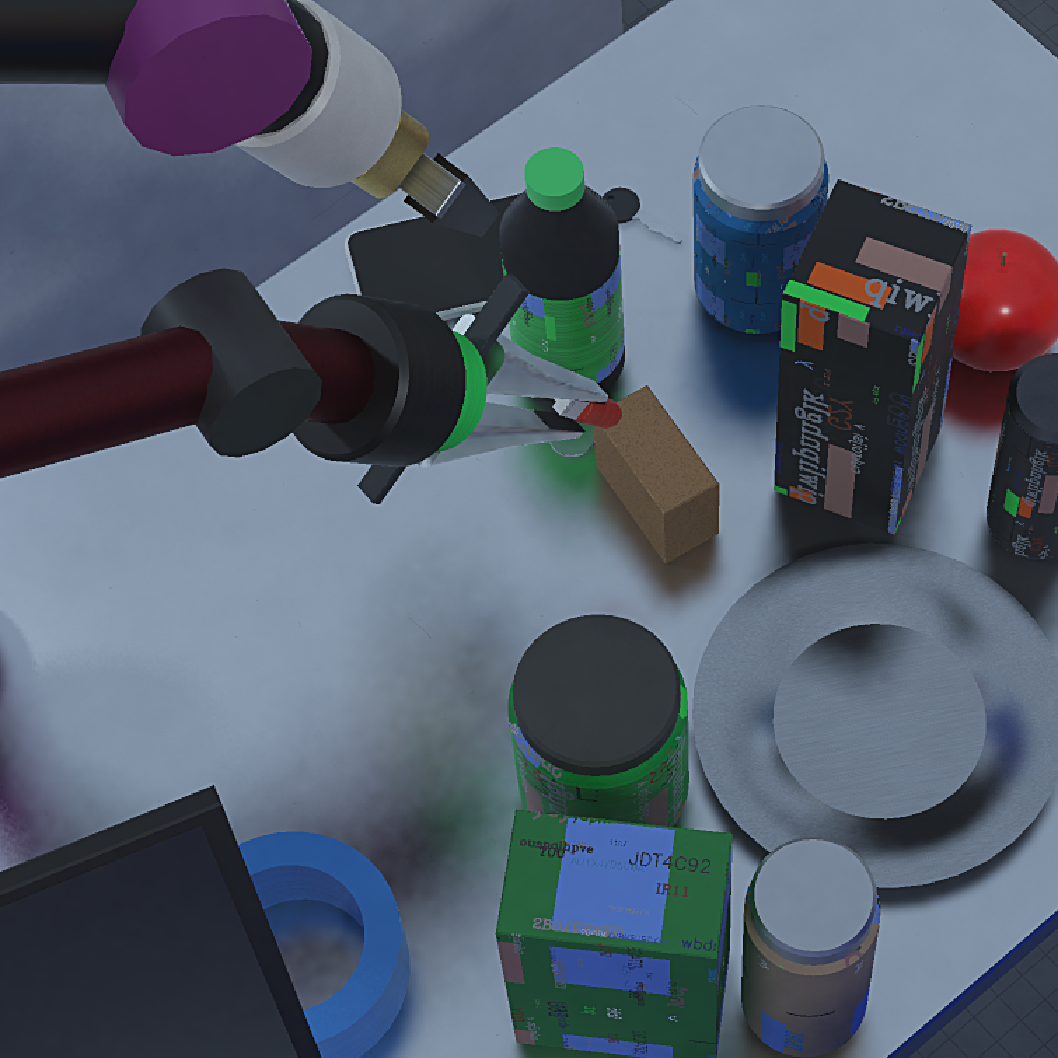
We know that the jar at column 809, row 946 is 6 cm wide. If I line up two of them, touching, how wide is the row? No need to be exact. 12 cm
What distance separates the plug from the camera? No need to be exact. about 141 cm
